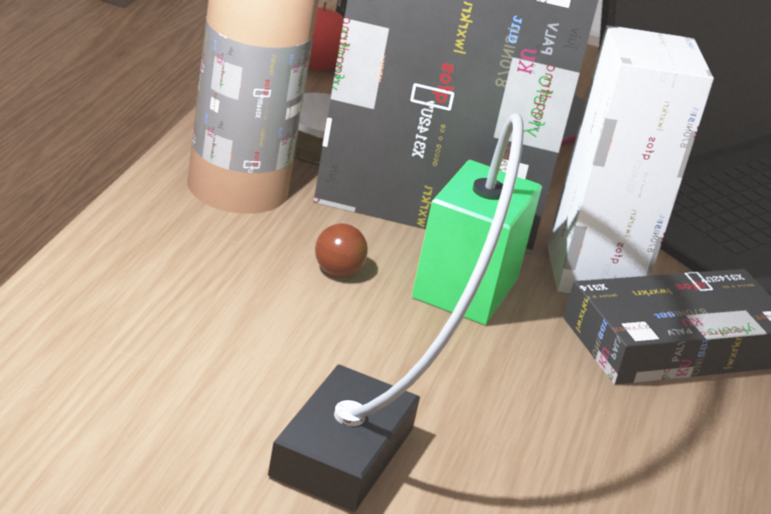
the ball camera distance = 1.186 m
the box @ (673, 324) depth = 1.167 m
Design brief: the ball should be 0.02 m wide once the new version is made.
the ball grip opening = 0.042 m
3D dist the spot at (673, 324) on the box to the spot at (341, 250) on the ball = 0.266 m
